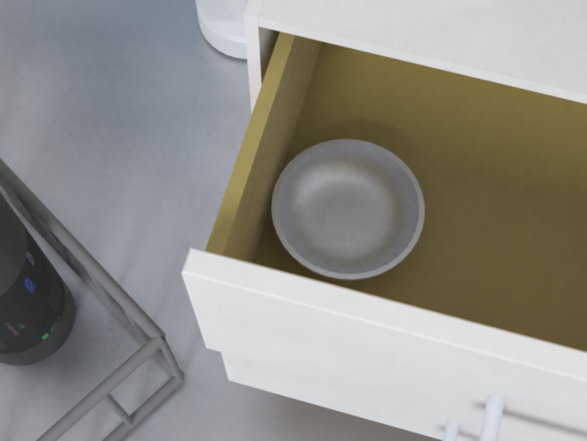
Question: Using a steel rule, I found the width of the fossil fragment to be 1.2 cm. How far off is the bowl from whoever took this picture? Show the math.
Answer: Physical size ≈ 8.4 cm
Endpoints: (271, 209), (424, 209)
Size in the image = 424 - 271 = 153 px
Focal length ≈ 880 px
Distance from the camera = focal length * physical size / size in the image = 880 * 8.4 / 153 = 48.3 cm
